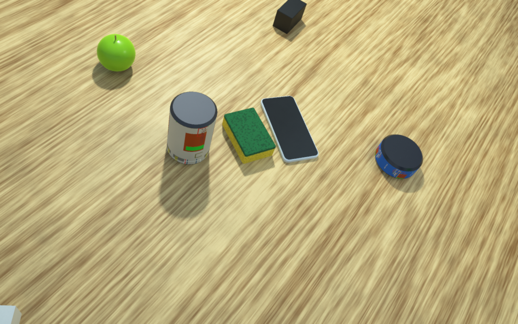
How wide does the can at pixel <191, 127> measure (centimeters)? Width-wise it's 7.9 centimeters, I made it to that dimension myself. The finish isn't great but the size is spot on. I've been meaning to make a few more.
7.9 centimeters.
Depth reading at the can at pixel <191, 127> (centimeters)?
77.9 centimeters.
